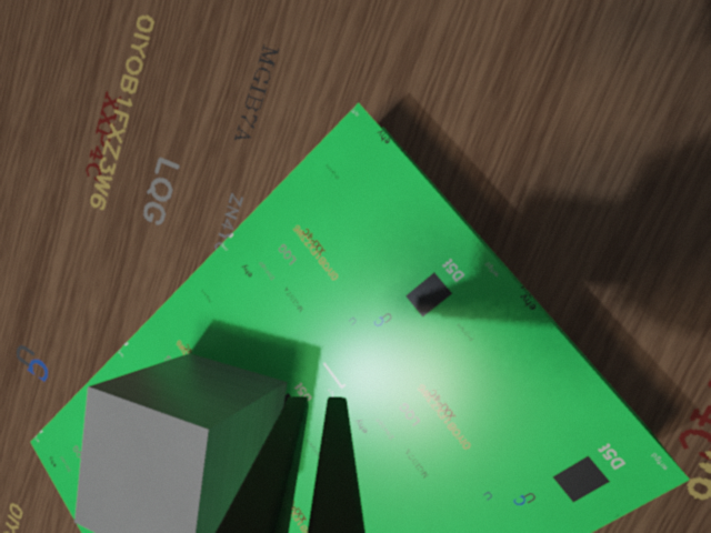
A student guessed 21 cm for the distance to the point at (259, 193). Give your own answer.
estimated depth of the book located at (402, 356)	16.6 cm
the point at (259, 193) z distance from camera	22.4 cm
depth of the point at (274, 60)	21.8 cm
